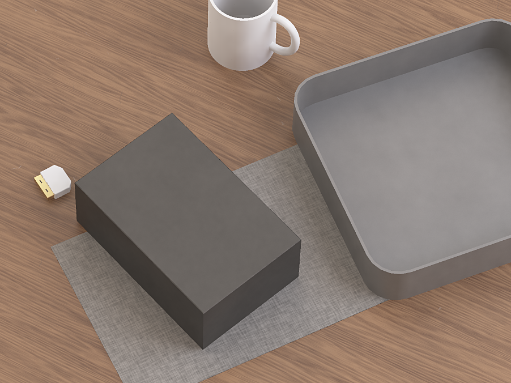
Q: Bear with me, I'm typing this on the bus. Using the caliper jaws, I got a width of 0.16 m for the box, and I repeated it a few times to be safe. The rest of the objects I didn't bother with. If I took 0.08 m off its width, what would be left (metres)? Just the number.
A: 0.08
